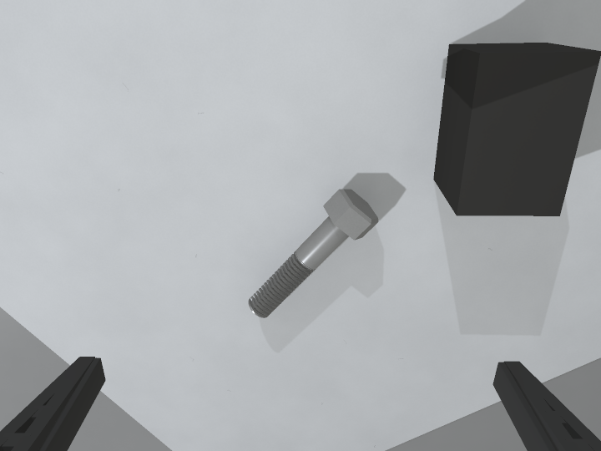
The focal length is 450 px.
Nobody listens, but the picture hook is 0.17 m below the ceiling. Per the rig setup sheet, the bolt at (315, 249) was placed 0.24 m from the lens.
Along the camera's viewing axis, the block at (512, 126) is 0.18 m out.
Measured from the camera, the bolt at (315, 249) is 0.24 m away.
